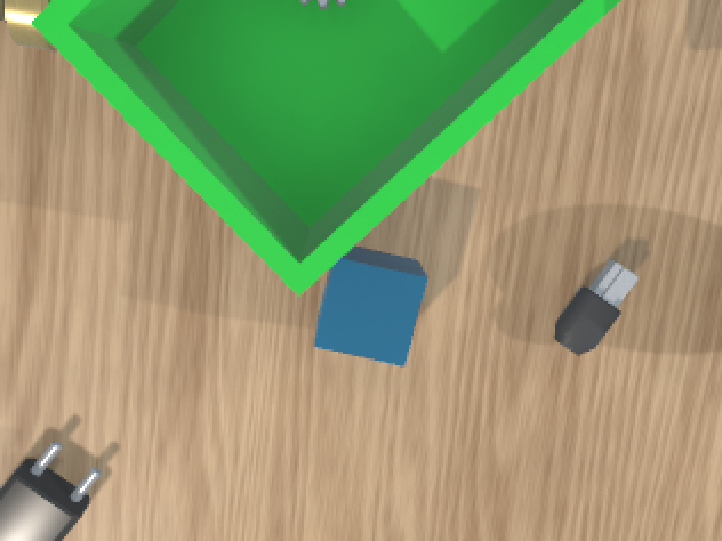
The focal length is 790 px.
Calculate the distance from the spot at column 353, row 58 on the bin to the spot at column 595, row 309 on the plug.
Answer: Approximately 135 mm
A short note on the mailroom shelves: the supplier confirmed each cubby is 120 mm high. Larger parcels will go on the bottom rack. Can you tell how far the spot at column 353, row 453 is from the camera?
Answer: Approximately 335 mm
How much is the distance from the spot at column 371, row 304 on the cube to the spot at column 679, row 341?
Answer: Approximately 137 mm
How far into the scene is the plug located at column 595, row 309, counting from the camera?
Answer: Approximately 309 mm
